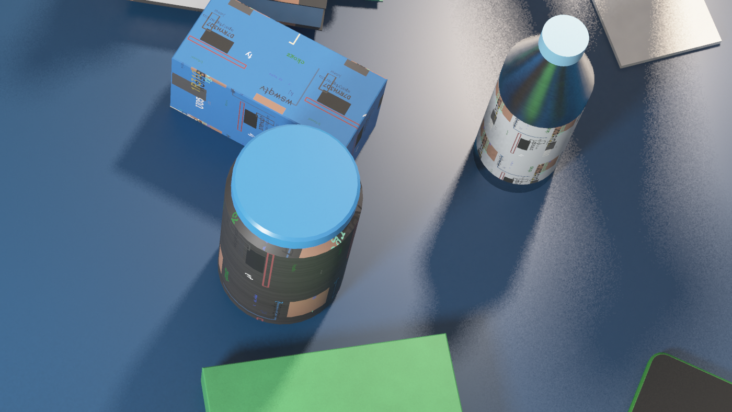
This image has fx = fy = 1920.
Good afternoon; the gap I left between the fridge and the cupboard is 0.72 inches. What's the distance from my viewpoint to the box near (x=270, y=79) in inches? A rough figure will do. 51 inches.
